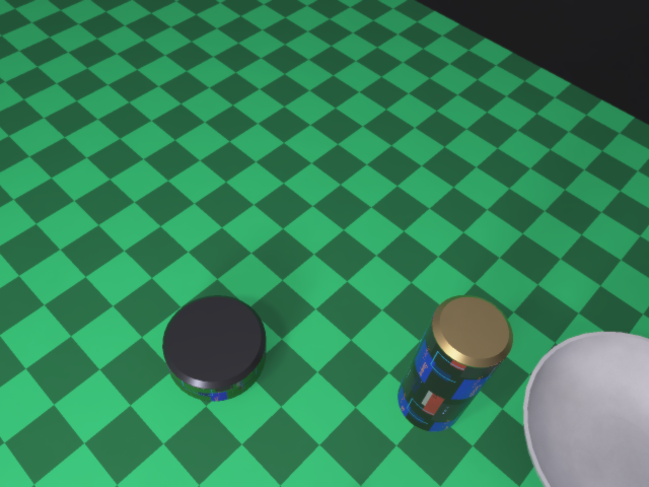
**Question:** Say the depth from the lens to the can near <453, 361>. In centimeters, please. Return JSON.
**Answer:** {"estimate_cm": 37.3}

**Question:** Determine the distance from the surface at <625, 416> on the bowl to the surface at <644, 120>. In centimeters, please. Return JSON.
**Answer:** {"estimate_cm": 149.9}

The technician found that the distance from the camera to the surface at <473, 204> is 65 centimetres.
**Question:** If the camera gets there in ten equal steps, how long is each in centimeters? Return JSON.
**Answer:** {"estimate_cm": 6.5}

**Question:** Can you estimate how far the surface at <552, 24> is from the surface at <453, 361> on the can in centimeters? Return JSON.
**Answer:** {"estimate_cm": 201.7}

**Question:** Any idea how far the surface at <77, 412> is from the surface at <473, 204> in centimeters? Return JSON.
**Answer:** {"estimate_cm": 45.1}

